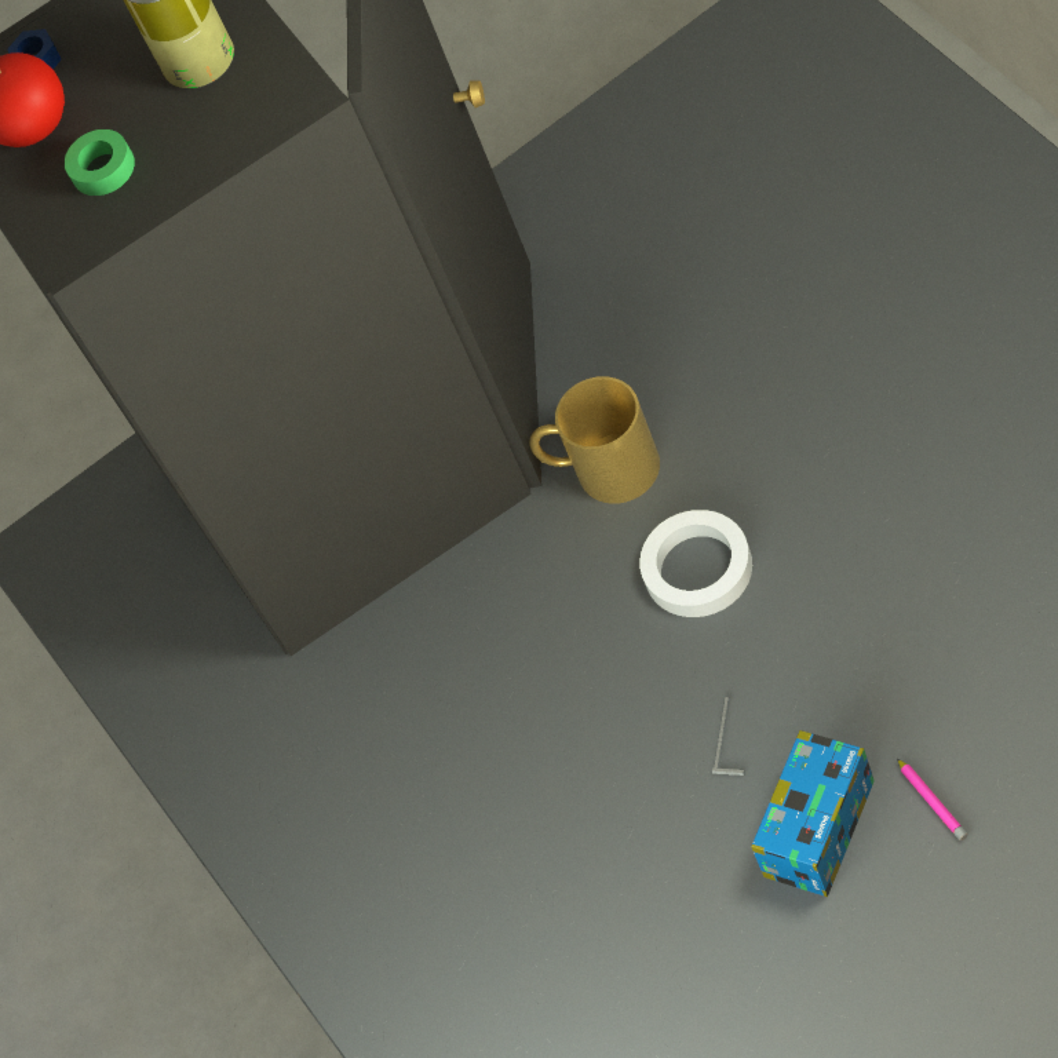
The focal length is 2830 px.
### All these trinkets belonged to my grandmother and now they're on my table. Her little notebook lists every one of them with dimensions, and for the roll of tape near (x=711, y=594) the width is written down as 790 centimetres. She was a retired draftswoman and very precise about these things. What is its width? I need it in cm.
It looks closer to 11 centimetres, so I'd double-check that 790 centimetres.

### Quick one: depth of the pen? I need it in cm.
263 centimetres.

